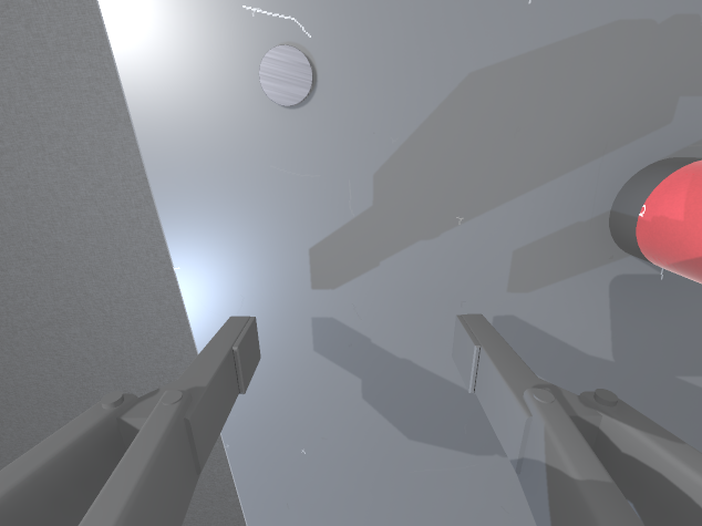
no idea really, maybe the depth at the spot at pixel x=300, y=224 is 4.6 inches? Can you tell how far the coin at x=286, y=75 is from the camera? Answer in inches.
4.9
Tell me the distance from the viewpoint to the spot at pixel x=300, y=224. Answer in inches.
5.7
